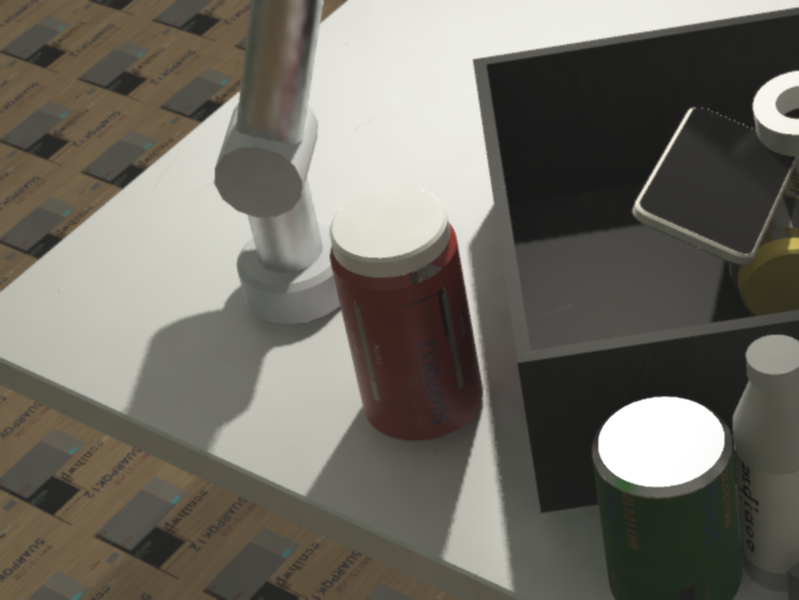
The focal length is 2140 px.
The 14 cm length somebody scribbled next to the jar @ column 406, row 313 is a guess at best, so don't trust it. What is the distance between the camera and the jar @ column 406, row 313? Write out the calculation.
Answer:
Actual size ≈ 15.8 cm
Edge pixels: (380, 189), (435, 438)
Apparent size = √((435 − 380)² + (438 − 189)²) = 255 px
Depth = focal length × actual size / apparent size = 2140 × 15.8 / 255 = 132.6 cm
